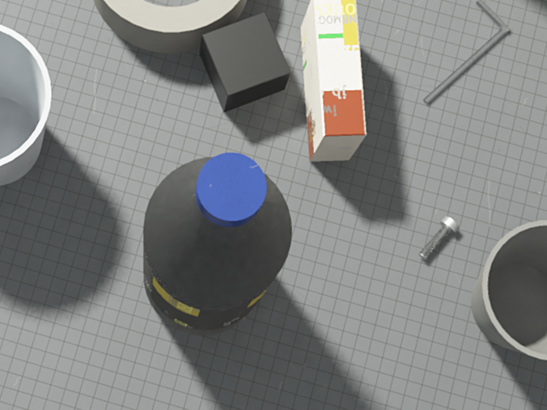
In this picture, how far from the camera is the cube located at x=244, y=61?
34.6 inches

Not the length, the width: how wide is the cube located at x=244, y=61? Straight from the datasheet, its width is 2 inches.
2 inches

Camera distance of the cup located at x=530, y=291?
35.4 inches

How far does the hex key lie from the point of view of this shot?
37 inches

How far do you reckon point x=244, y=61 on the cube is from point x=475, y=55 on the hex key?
6.5 inches

